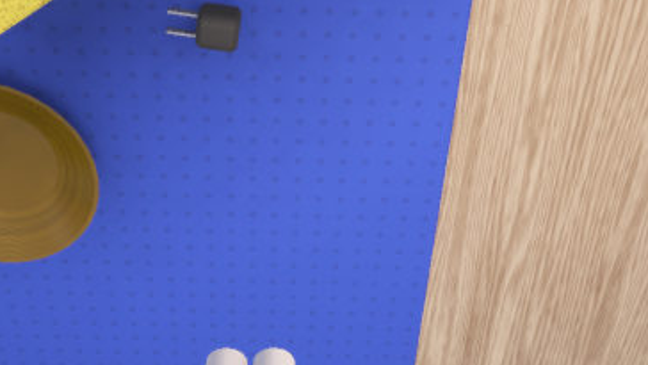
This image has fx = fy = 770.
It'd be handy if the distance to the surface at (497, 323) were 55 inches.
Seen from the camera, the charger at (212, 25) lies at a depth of 17.1 inches.
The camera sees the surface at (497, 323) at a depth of 62.9 inches.
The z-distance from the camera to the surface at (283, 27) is 18.4 inches.
